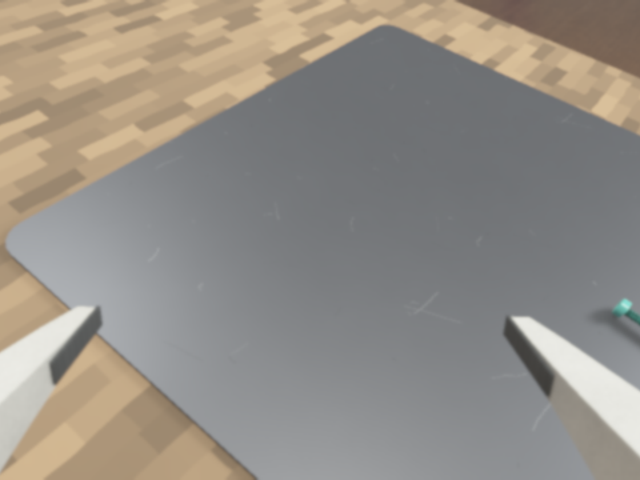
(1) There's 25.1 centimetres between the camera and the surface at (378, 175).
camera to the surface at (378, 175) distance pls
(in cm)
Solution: 25.1
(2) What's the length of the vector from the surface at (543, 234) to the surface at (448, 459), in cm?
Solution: 12.6
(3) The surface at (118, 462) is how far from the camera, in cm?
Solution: 14.7
